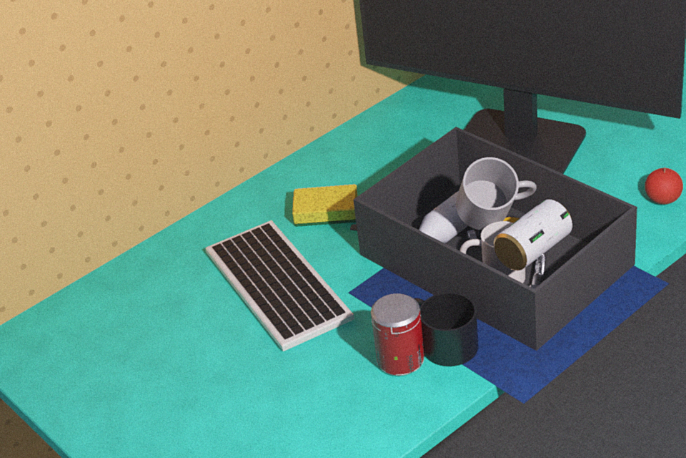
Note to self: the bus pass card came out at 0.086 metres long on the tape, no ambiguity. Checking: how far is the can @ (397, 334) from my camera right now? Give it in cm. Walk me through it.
True span ≈ 12.5 cm
Edges: (393, 294), (403, 374)
Apparent span = √((403 − 393)² + (374 − 294)²) = 81 px
Focal length ≈ 1390 px
Depth = focal length × true span / apparent span = 1390 × 12.5 / 81 = 214.5 cm
